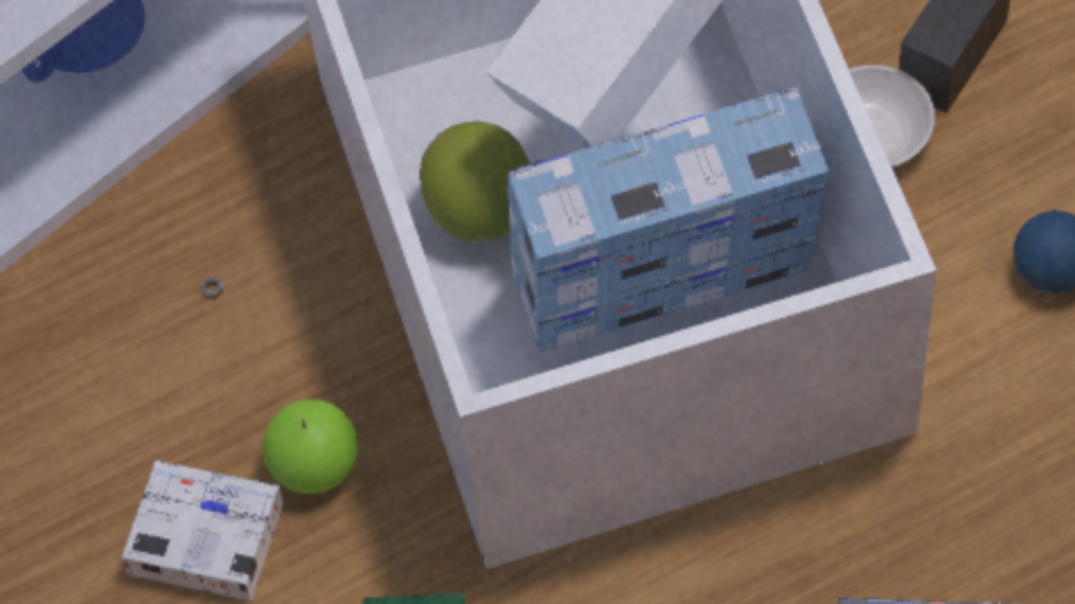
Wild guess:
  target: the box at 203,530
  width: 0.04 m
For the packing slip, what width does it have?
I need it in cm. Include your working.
Distance ≈ 201.8 cm
Opposite edges: (138, 516), (270, 544)
Apparent size = √((270 - 138)² + (544 - 516)²) = 135 px
Focal length ≈ 3120 px
Physical size = distance × apparent size / focal length = 201.8 × 135 / 3120 = 8.7 cm
